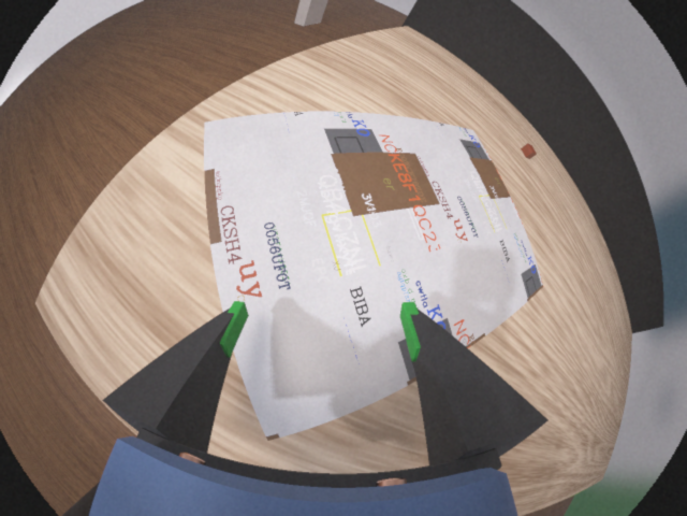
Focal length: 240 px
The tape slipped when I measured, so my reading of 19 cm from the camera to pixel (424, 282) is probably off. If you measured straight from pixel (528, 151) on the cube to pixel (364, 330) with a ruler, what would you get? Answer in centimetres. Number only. 39.3
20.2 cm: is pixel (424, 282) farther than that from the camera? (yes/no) No.
